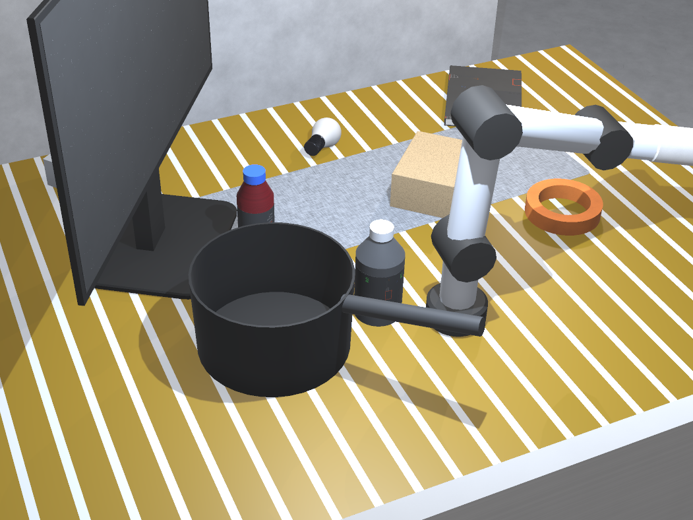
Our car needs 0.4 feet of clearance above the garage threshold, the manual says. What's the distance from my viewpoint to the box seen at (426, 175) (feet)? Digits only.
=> 5.1
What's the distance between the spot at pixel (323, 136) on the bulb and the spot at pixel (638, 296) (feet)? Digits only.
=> 1.8
